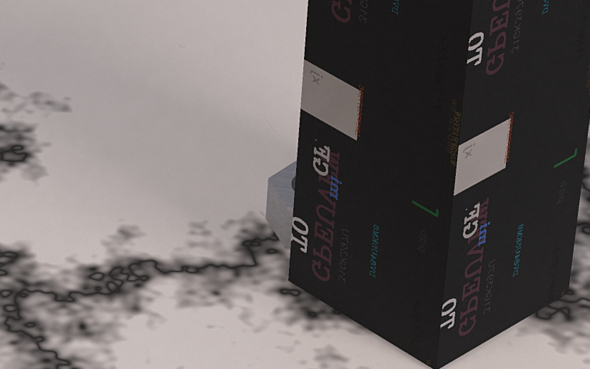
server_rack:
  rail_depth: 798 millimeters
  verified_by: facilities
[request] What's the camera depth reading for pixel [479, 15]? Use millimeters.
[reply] 1112
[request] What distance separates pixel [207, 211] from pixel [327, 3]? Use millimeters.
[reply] 128
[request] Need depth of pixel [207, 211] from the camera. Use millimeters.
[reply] 1256
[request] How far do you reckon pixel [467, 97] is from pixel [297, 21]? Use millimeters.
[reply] 247
